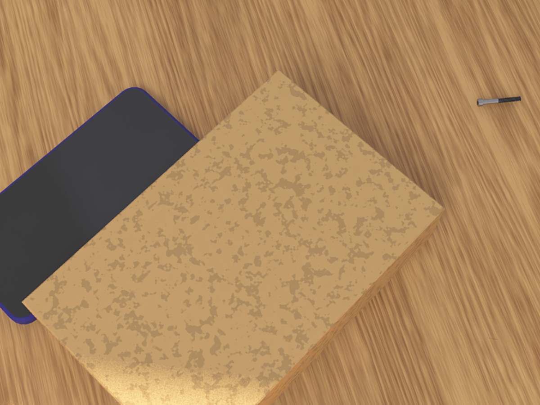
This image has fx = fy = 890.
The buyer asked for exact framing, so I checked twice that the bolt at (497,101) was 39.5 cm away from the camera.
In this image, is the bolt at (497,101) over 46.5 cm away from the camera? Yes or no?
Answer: No
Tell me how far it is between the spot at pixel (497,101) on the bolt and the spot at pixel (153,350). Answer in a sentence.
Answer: Going straight from the spot at pixel (497,101) on the bolt to the spot at pixel (153,350) covers 18.8 cm.
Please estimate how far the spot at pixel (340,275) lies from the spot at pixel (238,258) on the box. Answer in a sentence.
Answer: The segment joining the spot at pixel (238,258) on the box and the spot at pixel (340,275) has a length of 3.9 cm.
